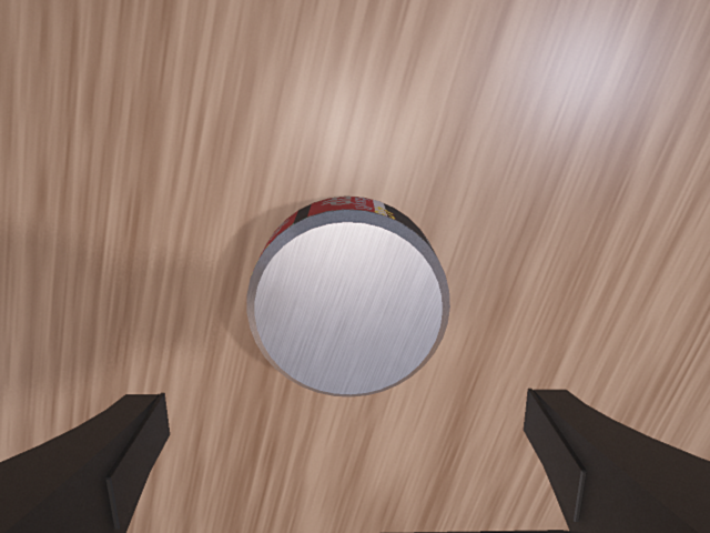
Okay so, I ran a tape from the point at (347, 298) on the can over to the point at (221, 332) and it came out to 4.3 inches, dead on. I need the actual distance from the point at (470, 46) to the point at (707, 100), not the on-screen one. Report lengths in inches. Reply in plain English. As the crow flies, the point at (470, 46) to the point at (707, 100) is 5.7 inches.
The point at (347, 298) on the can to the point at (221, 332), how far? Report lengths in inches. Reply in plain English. From the point at (347, 298) on the can to the point at (221, 332) it is 4.3 inches.
